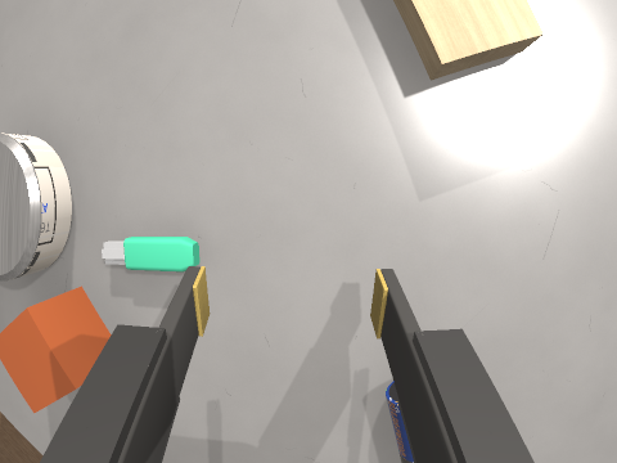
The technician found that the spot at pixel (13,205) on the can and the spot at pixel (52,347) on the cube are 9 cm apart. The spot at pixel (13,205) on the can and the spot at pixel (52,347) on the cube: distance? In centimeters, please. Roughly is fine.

Straight line: 9 cm.

